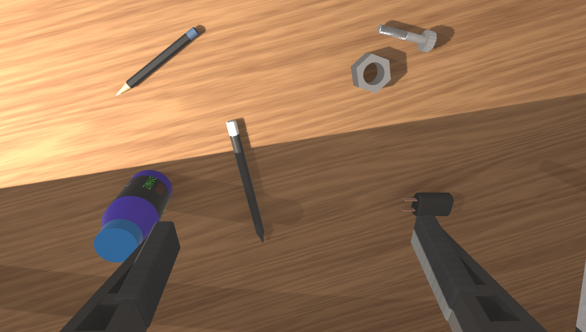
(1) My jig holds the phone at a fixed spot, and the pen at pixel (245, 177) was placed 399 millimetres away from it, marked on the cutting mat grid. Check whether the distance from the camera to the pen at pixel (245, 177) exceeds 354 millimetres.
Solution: Yep.
